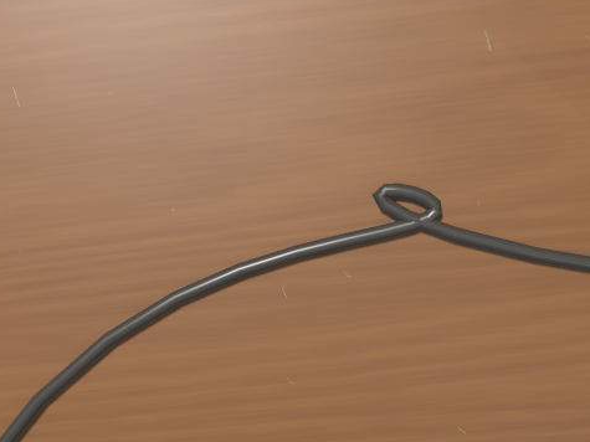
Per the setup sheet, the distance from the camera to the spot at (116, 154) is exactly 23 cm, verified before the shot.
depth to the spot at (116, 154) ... 23 cm.
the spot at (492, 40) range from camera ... 22.7 cm.
